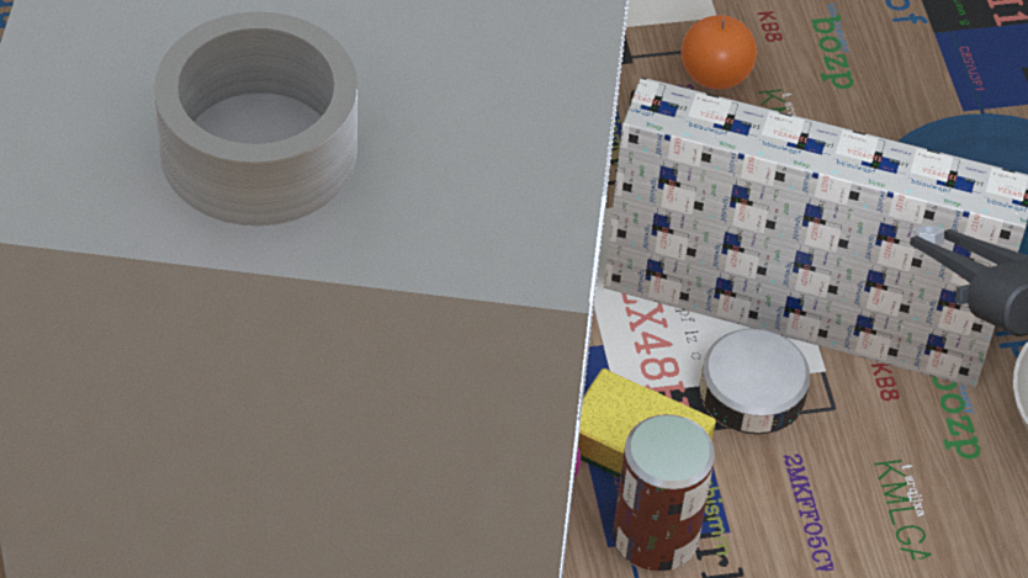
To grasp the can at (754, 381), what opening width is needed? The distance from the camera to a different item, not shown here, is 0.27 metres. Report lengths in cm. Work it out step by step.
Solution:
Depth: about 209.6 cm
Edge pixels: (701, 371), (806, 392)
Apparent size = sqrt((806 - 701)^2 + (392 - 371)^2) = 107 px
Focal length: about 2660 px
Real size = depth * apparent size / focal length = 209.6 * 107 / 2660 = 8.4 cm
